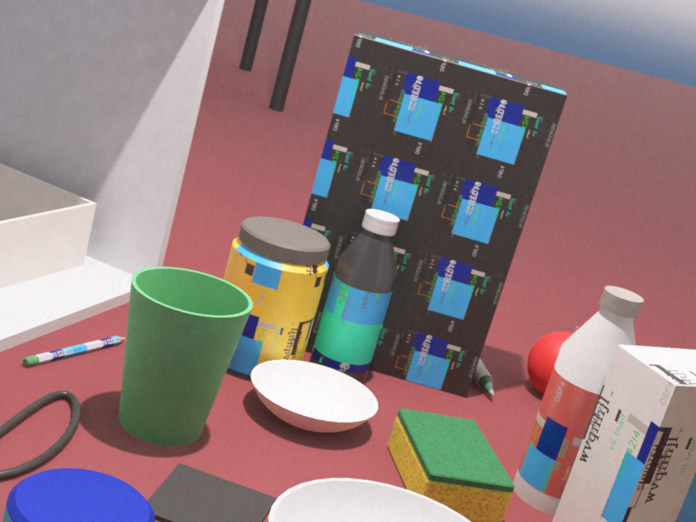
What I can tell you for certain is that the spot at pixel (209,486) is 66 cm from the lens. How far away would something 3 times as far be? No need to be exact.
198 cm
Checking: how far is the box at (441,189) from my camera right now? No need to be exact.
86 cm
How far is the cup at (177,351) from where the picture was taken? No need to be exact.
67 cm
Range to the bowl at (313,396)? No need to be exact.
81 cm
